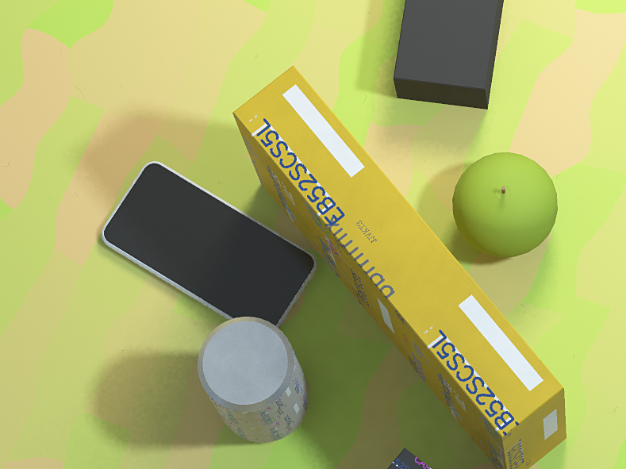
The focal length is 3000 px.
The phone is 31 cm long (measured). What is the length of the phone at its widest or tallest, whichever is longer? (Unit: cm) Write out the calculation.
Physical span ≈ 31.0 cm (from the question)
Answer: 31.0 cm
